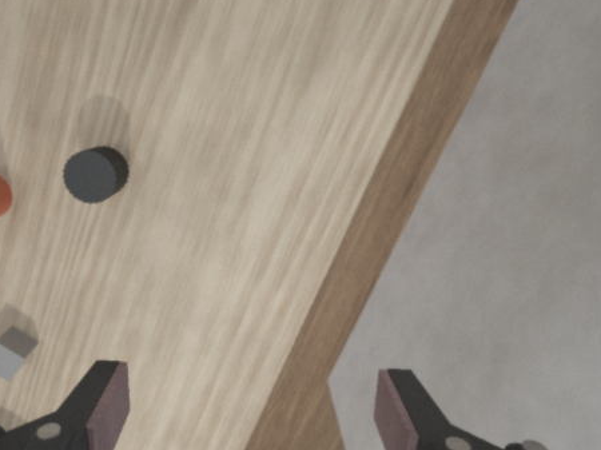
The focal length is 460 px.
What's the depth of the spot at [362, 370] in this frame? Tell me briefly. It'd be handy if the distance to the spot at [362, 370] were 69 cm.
Roughly 99.4 cm.
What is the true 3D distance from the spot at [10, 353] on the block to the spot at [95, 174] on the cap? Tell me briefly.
Estimated: 15.4 cm.
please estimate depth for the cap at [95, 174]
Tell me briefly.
Depth: 27.6 cm.
